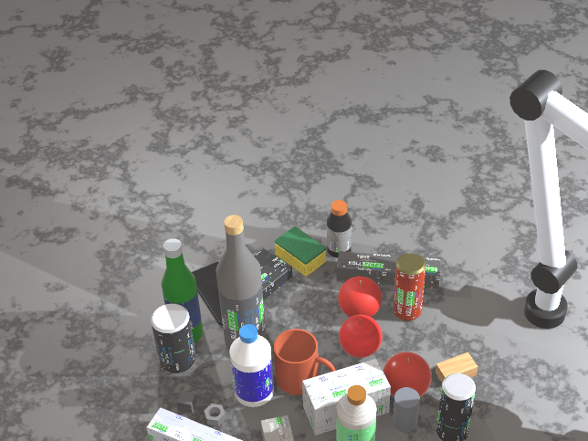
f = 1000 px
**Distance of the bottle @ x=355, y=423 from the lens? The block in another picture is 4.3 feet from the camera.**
5.2 feet

